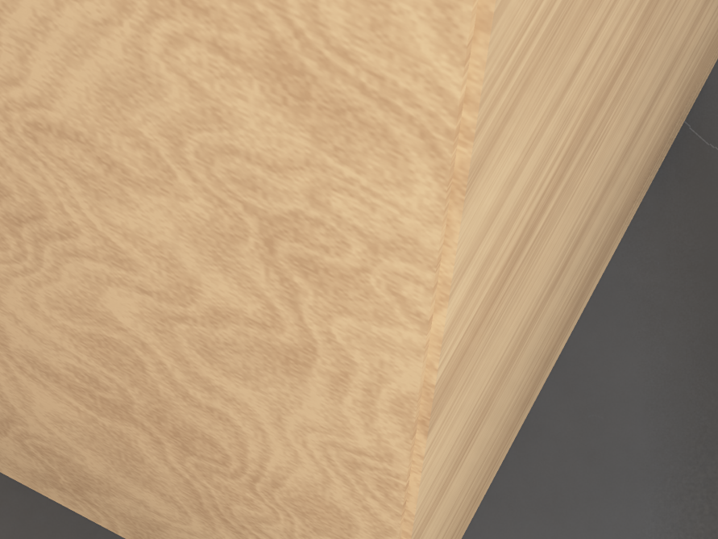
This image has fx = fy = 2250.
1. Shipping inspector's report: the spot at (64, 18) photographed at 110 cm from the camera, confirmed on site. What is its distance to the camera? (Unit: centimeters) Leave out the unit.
110
